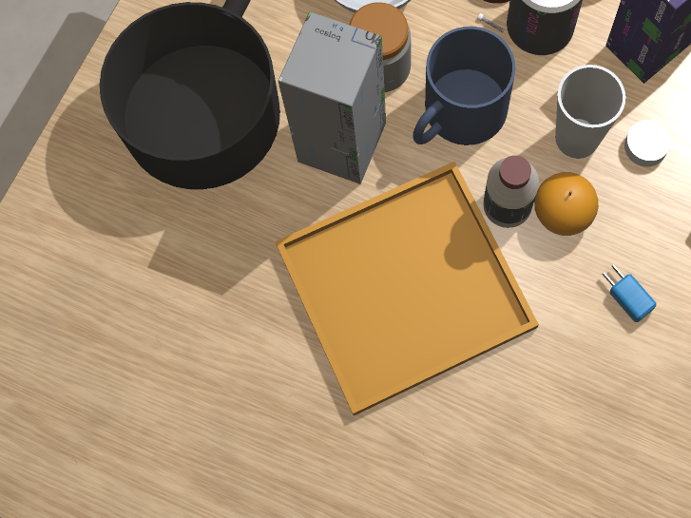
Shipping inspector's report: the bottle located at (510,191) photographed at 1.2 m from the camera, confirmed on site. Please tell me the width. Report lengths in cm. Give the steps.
Distance = 120.0 cm (as stated)
Opposite edges: (486, 185), (534, 197)
Span in pixels = √((534 − 486)² + (197 − 185)²) = 49 px
Focal length ≈ 1260 px
Actual span = distance × span in pixels / focal length = 120.0 × 49 / 1260 = 4.7 cm
